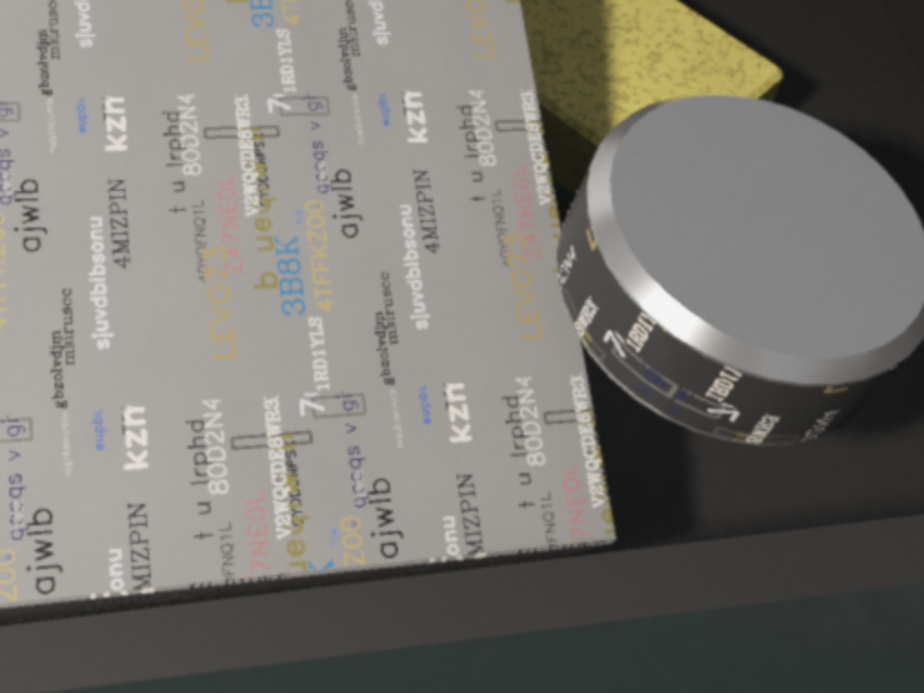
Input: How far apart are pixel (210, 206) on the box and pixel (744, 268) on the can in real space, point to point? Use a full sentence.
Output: Measured in 3D, the distance from pixel (210, 206) on the box to pixel (744, 268) on the can is 124 millimetres.
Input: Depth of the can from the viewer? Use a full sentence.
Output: The camera is separated from the can by 316 millimetres.
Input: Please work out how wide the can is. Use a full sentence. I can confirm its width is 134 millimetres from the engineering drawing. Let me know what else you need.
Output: The physical width of the can comes out to 134 millimetres.
